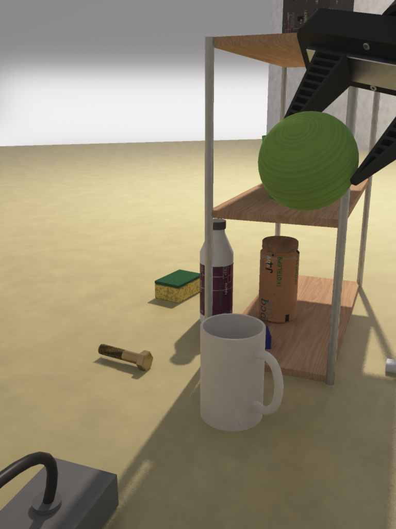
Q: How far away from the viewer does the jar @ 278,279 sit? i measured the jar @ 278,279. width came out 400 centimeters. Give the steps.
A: 400 centimeters can't be right, so I'll go by the picture.
Actual size: about 6.2 cm
Opposite edges: (259, 279), (297, 280)
Size in the image = sqrt((297 - 259)^2 + (280 - 279)^2) = 38 px
Focal length: about 520 px
Distance from the camera = focal length * actual size / size in the image = 520 * 6.2 / 38 = 84.8 cm
